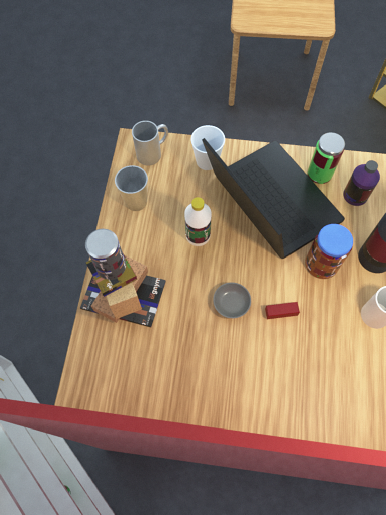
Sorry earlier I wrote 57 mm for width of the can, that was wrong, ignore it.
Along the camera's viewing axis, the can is 963 mm out.
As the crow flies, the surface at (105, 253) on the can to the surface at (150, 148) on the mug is 465 mm.
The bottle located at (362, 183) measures 66 mm across.
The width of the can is 64 mm.
